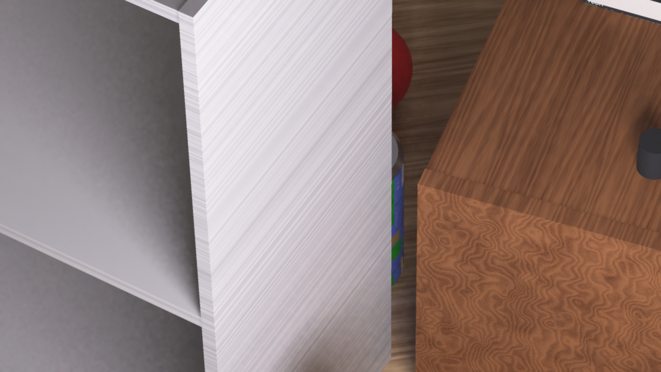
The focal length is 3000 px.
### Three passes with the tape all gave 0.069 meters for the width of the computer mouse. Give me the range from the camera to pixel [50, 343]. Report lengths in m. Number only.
2.06

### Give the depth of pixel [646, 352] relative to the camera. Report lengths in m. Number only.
1.91

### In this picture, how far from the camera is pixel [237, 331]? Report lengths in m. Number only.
1.78

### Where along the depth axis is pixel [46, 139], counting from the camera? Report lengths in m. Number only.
1.84

